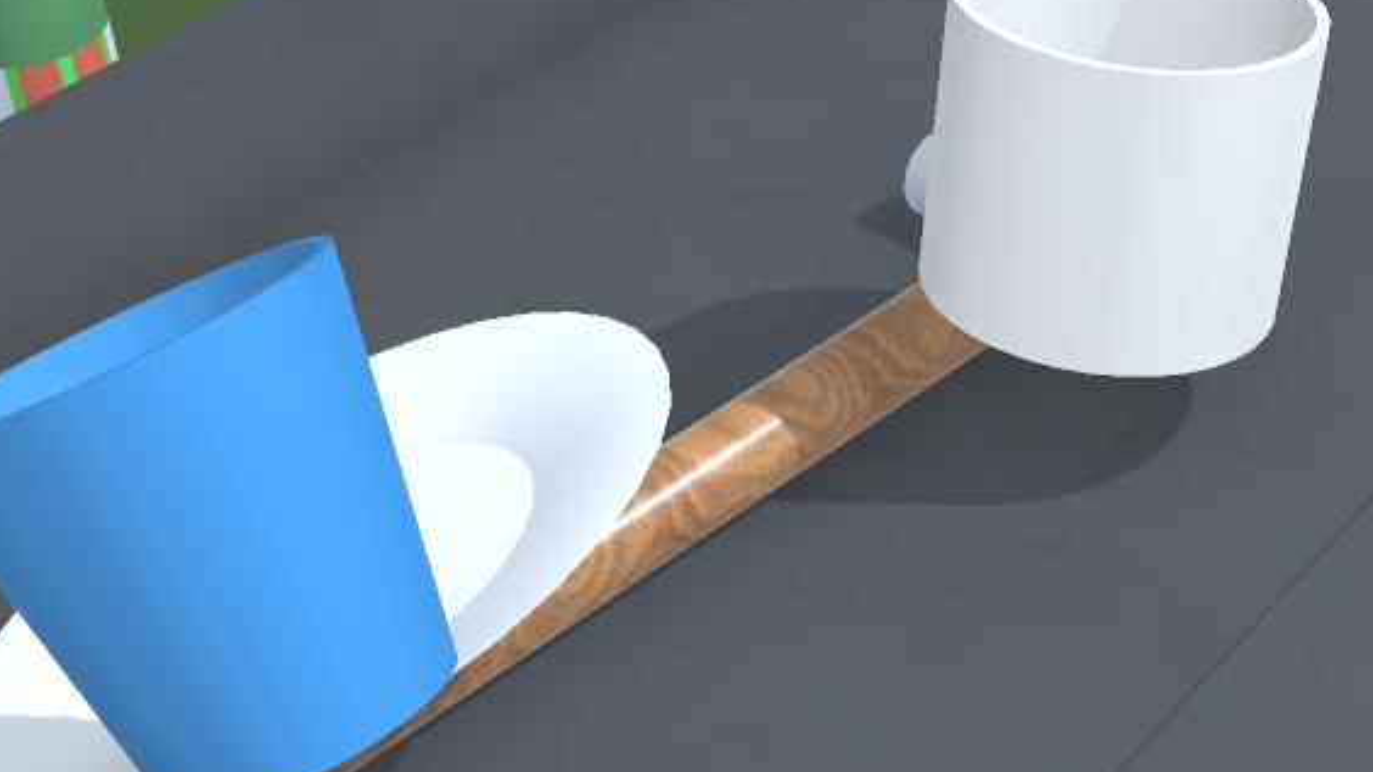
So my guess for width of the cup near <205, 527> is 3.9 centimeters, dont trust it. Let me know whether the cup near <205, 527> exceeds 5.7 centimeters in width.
Yes
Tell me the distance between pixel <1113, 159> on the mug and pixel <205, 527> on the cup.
23.4 centimeters
